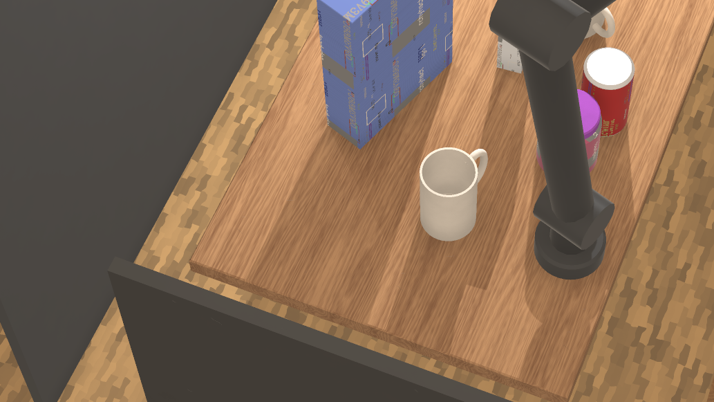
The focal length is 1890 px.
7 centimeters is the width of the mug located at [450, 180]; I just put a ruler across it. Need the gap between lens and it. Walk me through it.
True span: about 7.0 cm (as stated)
Opposite edges: (420, 192), (476, 195)
Span in the image = sqrt((476 - 420)^2 + (195 - 192)^2) = 56 px
Depth = focal length * true span / span in the image = 1890 * 7.0 / 56 = 236.2 cm
